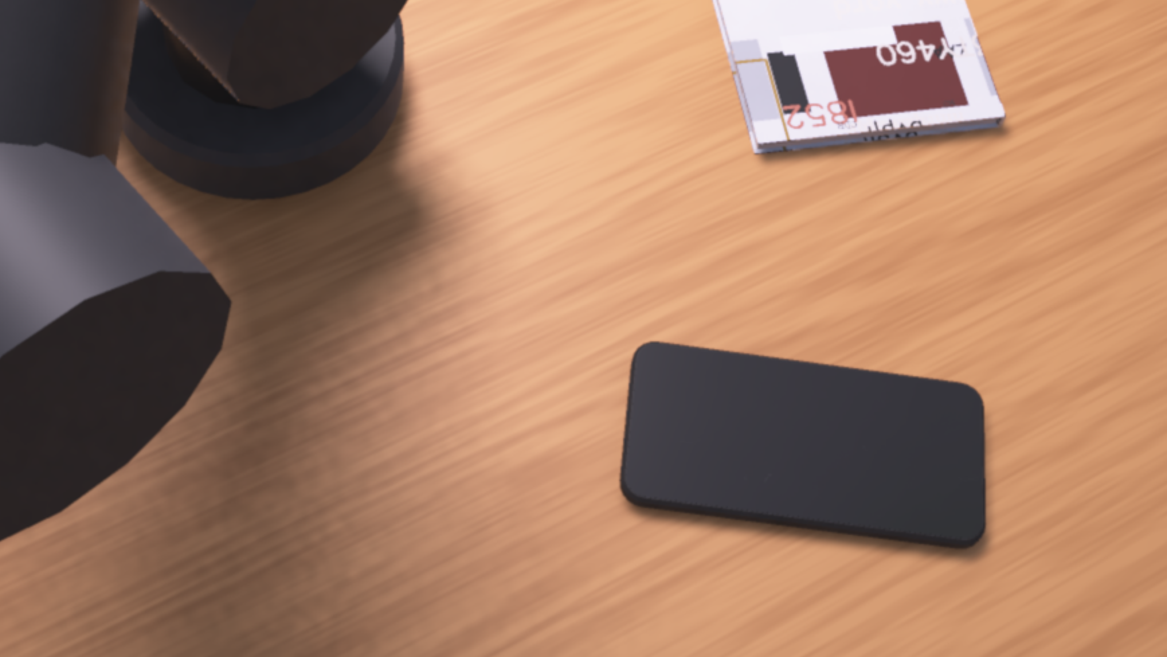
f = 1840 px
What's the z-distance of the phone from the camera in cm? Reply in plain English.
The phone sits 75.9 cm from the camera.
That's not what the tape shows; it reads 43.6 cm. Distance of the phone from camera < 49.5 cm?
yes
